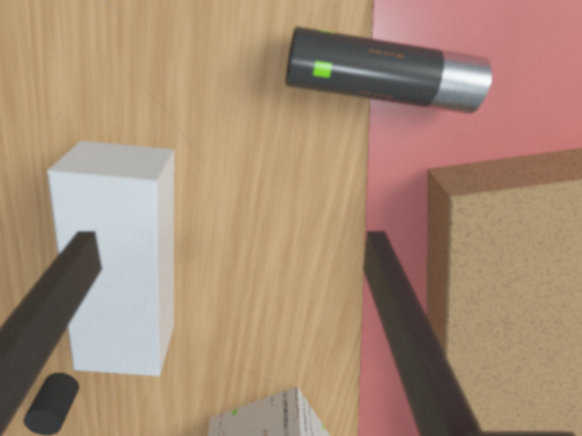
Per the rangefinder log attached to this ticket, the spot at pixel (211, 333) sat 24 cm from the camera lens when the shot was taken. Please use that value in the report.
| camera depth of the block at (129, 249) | 17 cm. |
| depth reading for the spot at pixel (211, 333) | 24 cm. |
